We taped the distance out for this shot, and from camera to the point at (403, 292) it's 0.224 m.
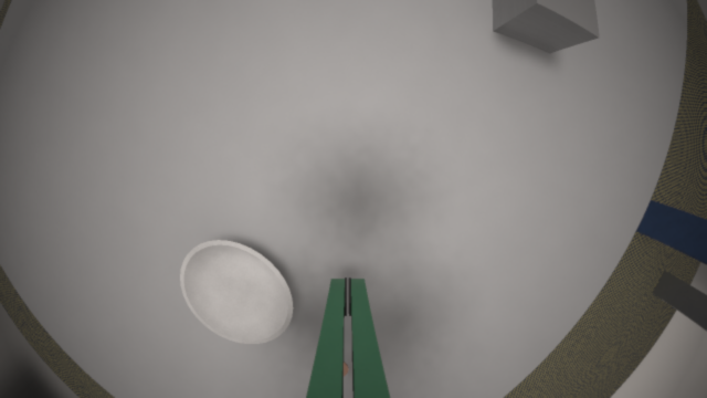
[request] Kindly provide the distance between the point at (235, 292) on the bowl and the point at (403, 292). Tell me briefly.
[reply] 0.147 m
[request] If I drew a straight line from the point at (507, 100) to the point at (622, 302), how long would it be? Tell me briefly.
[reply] 3.398 m
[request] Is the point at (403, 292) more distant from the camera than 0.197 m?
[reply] yes
